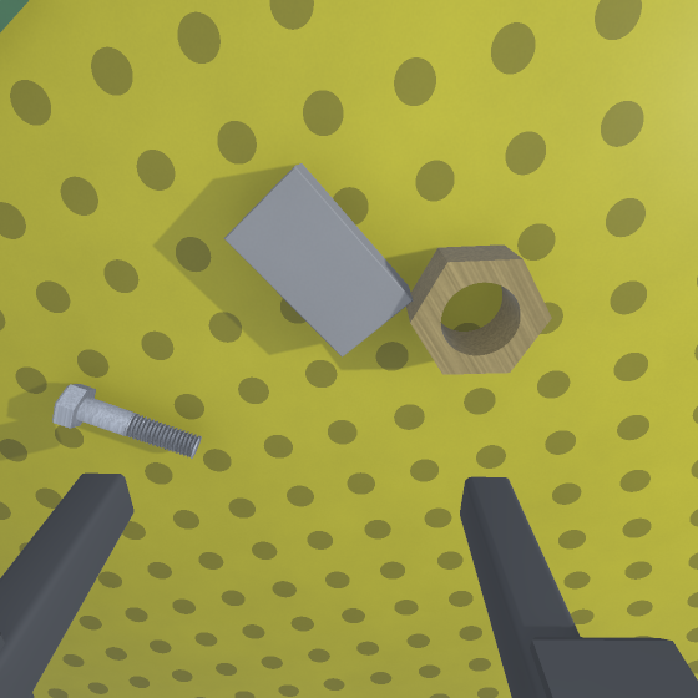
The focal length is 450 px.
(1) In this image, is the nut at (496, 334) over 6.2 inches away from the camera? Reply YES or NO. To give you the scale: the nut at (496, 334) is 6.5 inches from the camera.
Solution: YES
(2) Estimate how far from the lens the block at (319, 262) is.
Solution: roughly 5.9 inches
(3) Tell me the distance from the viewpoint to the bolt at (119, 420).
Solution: roughly 7.4 inches
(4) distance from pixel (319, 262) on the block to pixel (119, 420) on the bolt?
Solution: roughly 4.4 inches
